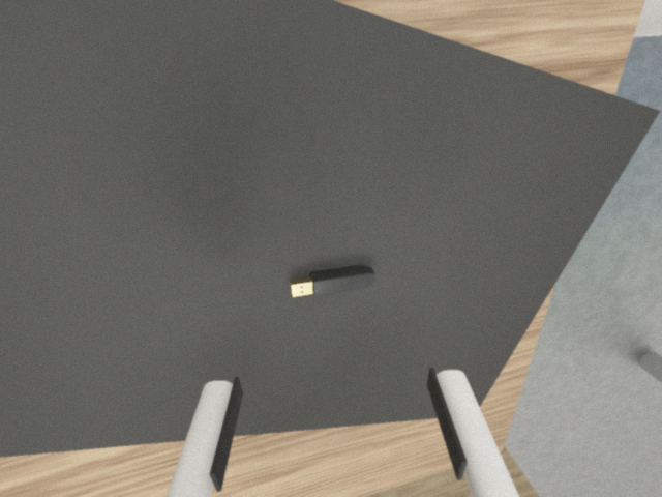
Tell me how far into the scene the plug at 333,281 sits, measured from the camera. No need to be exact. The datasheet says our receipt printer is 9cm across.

19cm

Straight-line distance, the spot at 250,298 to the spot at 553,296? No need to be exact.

166cm

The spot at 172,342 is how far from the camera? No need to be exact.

20cm

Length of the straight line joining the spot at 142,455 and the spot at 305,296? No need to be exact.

17cm

